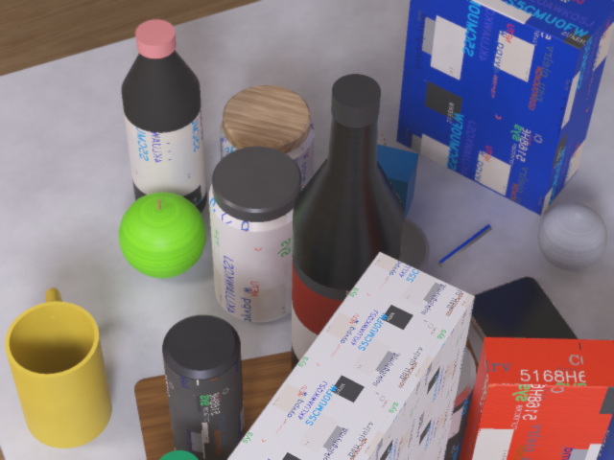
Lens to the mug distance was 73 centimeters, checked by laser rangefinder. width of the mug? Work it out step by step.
Distance = 73.0 cm (your figure)
Opposite edges: (14, 380), (102, 356)
Apparent size = sqrt((102 - 14)**2 + (380 - 356)**2) = 91 px
Focal length ~ 1300 px
Real size = distance * apparent size / focal length = 73.0 * 91 / 1300 = 5.1 cm
